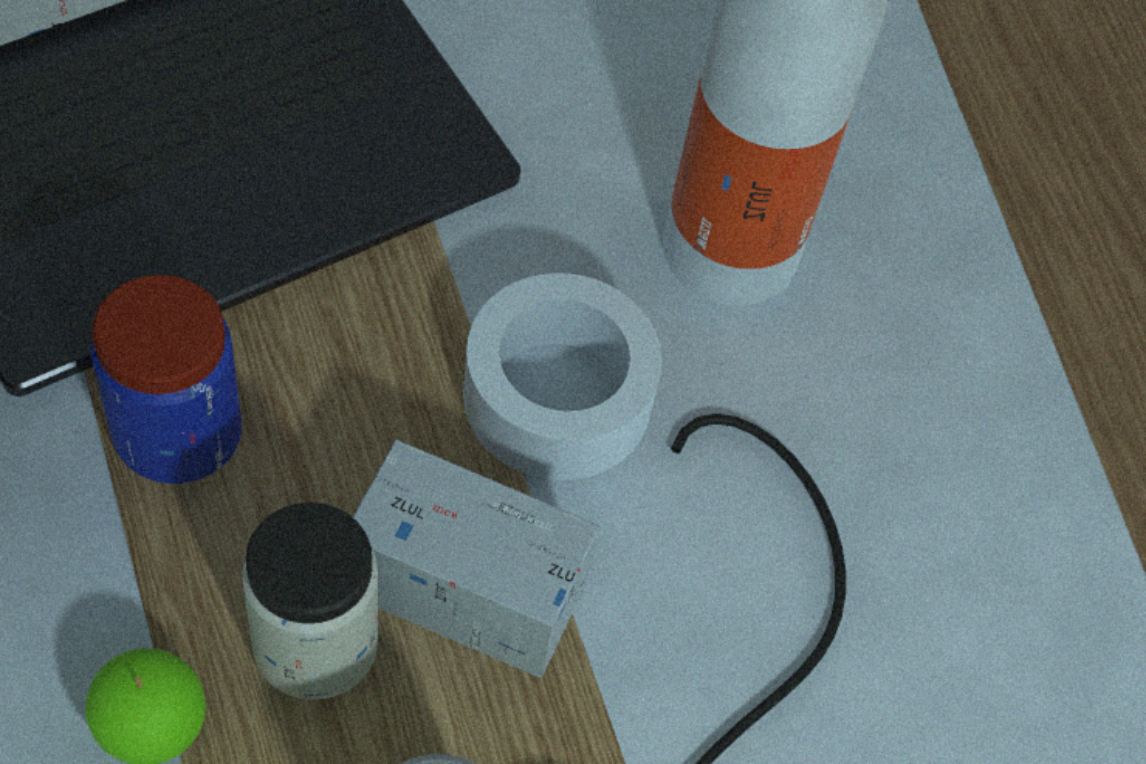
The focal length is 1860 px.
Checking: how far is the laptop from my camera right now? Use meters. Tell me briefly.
1.162m, roughly.
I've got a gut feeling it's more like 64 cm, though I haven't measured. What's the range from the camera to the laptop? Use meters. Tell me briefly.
The laptop sits about 1.162m away.
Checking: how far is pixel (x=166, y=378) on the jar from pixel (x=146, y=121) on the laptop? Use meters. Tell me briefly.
Somewhere around 0.271m.
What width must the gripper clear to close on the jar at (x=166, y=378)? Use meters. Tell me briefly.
Around 0.07m, I'd say.
